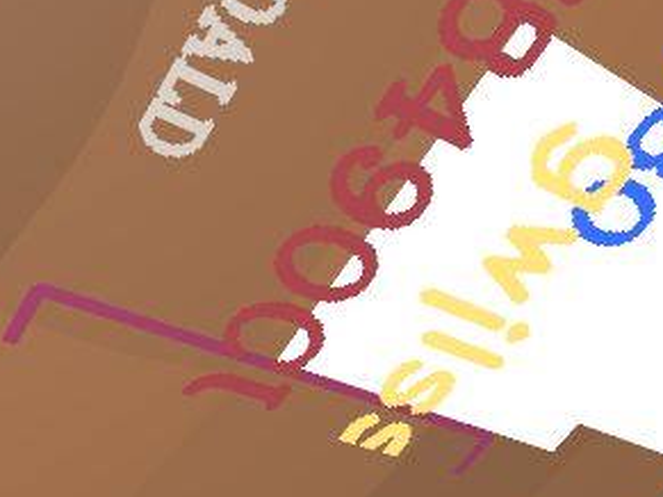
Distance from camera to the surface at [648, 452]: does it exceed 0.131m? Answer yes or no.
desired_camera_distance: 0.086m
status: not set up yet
Yes
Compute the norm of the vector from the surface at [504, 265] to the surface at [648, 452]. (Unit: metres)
I get 0.093m.
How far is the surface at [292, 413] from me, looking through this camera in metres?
Roughly 0.21m from the viewpoint.
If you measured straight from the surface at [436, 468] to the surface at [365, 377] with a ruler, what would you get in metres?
I get 0.043m.
